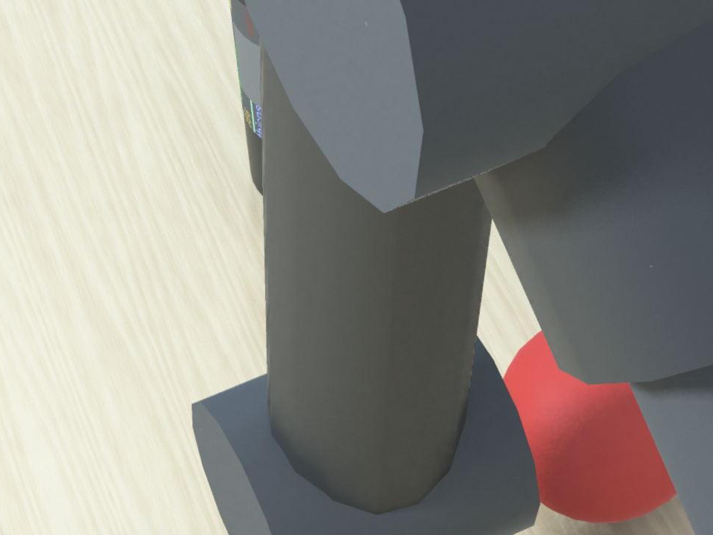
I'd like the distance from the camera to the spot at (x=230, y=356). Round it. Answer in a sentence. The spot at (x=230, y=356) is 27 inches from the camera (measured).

It's 27 inches away.

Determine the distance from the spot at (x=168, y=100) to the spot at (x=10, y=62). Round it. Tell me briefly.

Straight line: 2 inches.

